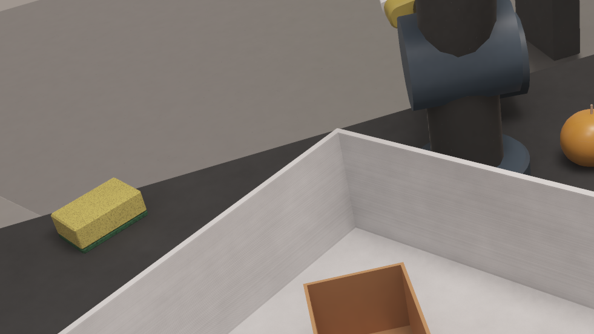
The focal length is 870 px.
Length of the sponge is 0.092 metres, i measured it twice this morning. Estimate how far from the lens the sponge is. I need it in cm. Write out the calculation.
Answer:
True span ≈ 9.2 cm (given)
Edge pixels: (60, 237), (140, 191)
Span in the image = √((140 − 60)² + (237 − 191)²) = 92 px
Depth = focal length × true span / span in the image = 870 × 9.2 / 92 = 87.0 cm
